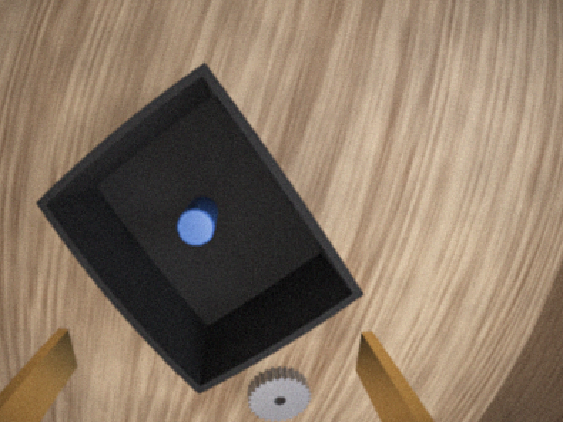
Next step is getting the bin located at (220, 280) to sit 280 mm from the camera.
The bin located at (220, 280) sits 257 mm from the camera.
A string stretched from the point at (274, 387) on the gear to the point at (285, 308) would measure 102 mm.
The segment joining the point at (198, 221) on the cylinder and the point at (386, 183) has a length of 151 mm.
